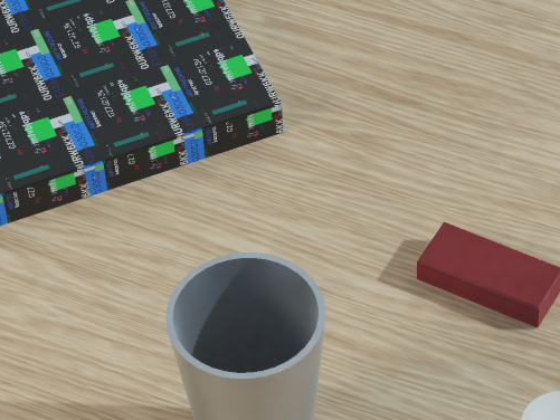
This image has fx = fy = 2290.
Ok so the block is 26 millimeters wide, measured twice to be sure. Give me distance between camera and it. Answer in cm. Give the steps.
Actual size ≈ 2.6 cm, as given
Edge pixels: (478, 303), (501, 245)
Size in the image = √((501 - 478)² + (303 - 245)²) = 62 px
Distance = focal length × actual size / size in the image = 2290 × 2.6 / 62 = 96.0 cm
